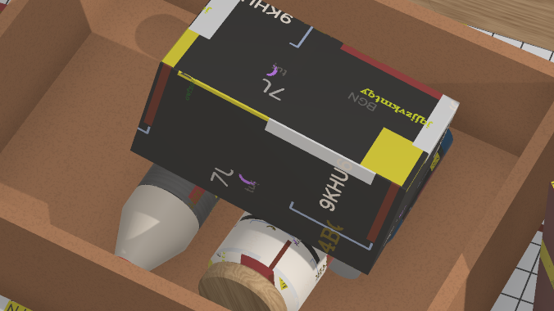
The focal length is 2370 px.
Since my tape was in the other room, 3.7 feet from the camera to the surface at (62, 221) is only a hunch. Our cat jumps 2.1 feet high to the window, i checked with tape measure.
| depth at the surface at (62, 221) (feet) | 5.8 |
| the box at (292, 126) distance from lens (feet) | 5.2 |
